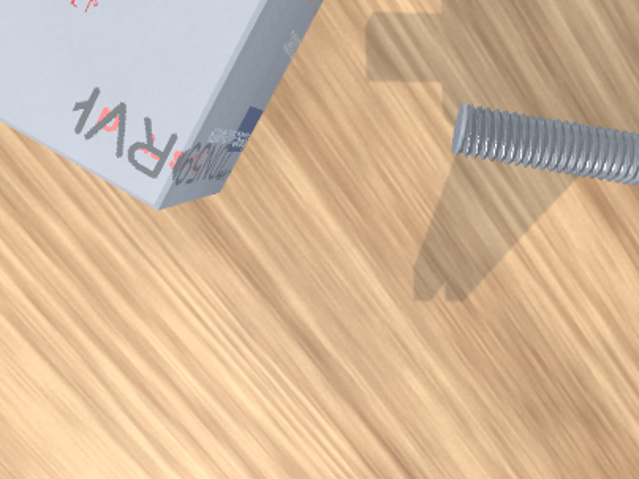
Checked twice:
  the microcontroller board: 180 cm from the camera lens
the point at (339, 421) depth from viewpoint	16.3 cm
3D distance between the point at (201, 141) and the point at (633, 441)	14.1 cm
